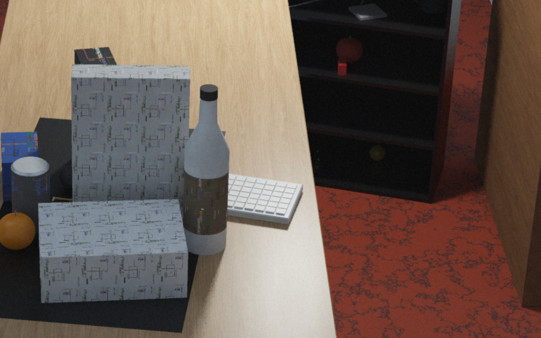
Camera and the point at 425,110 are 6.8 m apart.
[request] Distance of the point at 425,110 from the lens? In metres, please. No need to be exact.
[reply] 6.8 m
